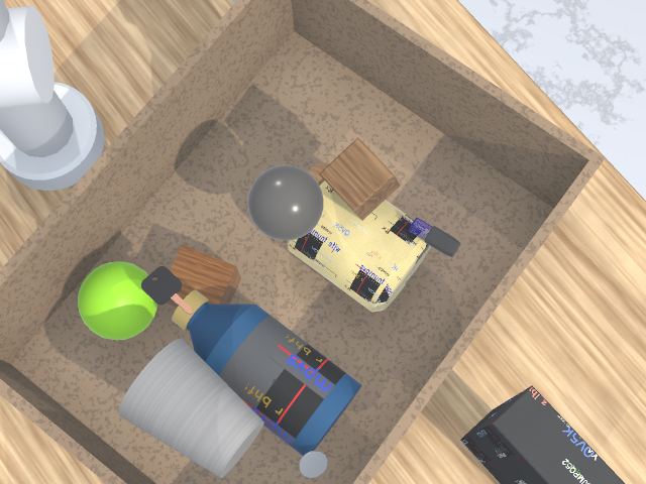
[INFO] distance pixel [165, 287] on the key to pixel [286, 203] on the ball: 120 millimeters
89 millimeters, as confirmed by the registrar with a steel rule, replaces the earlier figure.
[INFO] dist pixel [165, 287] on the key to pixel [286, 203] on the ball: 89 millimeters
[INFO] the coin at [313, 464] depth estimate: 499 millimeters
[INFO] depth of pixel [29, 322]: 553 millimeters
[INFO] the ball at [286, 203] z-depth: 493 millimeters
